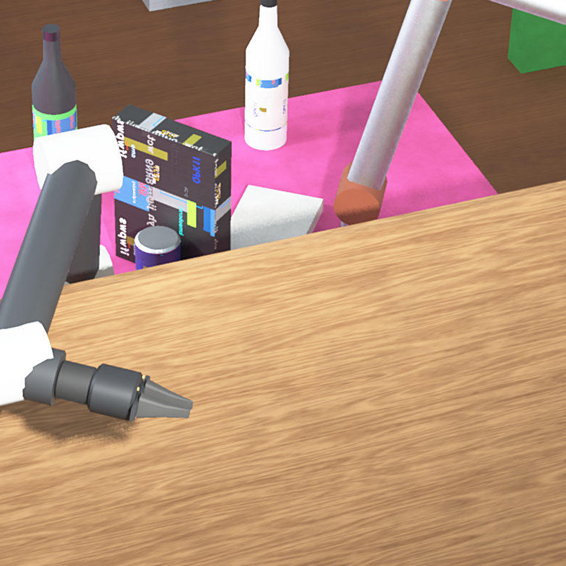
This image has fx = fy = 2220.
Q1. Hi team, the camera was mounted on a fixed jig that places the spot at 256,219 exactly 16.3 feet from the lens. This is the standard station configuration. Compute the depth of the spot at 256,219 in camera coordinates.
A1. 16.3 feet

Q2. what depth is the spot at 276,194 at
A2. 16.6 feet

